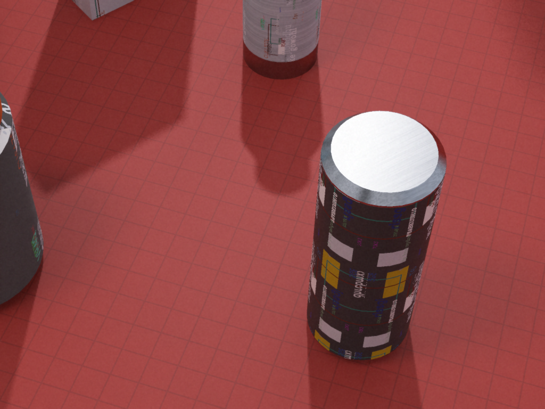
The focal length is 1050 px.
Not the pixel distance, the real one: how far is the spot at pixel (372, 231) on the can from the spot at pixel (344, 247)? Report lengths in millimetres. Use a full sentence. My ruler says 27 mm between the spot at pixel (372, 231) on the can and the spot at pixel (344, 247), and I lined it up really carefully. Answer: The 3D distance between the spot at pixel (372, 231) on the can and the spot at pixel (344, 247) comes to 27 mm.
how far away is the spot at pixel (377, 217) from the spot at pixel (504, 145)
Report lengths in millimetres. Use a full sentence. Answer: The direct distance between the spot at pixel (504, 145) and the spot at pixel (377, 217) works out to 279 mm.
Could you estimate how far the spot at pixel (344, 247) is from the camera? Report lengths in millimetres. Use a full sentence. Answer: Relative to the camera, the spot at pixel (344, 247) sits at a depth of 589 mm.
